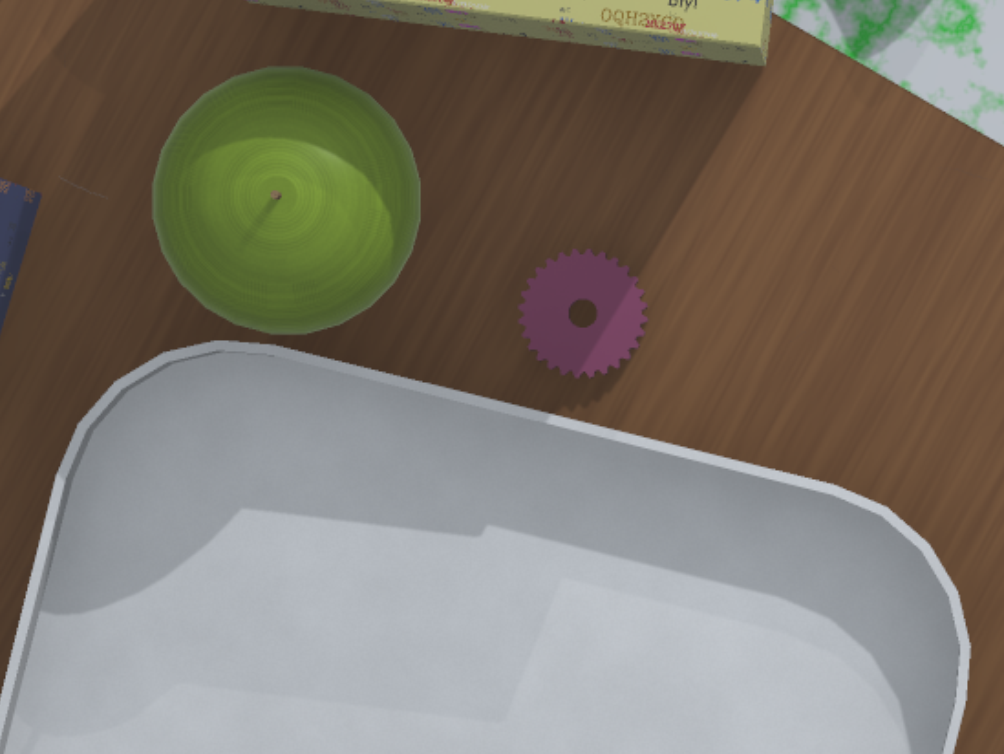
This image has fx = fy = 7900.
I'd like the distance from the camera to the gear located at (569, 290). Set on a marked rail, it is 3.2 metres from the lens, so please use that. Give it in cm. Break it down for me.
Depth ≈ 320.0 cm (as stated)
There's nothing to calculate: the depth is 320.0 cm.
